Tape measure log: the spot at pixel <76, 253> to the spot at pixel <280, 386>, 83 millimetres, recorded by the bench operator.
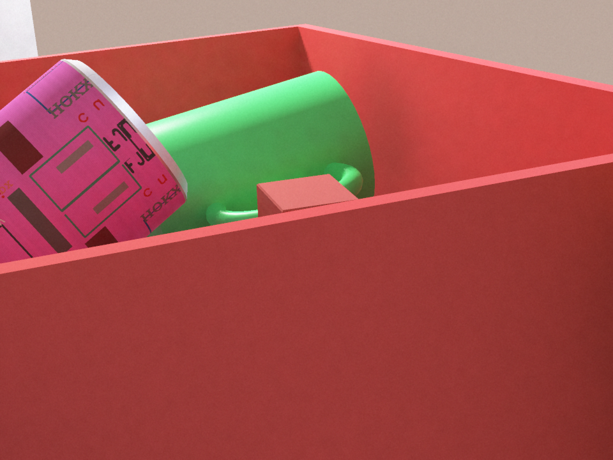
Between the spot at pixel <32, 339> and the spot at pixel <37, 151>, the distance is 231 millimetres.
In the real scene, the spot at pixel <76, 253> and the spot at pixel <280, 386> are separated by 83 millimetres, point to point.
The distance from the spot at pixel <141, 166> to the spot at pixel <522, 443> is 248 millimetres.
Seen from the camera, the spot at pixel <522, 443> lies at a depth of 421 millimetres.
